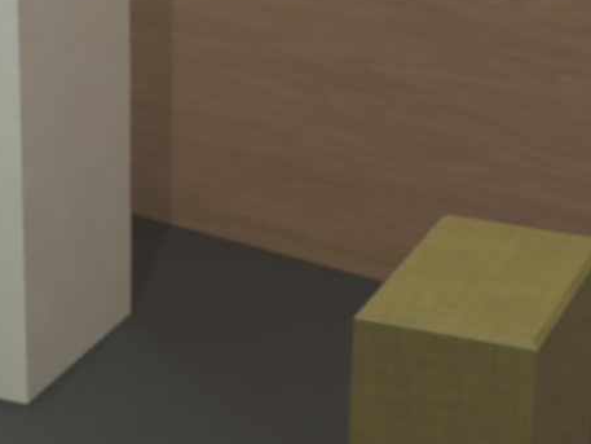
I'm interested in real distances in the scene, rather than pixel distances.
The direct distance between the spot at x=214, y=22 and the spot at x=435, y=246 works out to 1.88 m.
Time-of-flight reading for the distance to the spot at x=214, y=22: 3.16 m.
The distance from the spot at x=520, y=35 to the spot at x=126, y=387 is 0.74 m.
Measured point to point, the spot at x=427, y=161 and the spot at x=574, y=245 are 1.69 m apart.
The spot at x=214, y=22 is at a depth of 3.16 m.
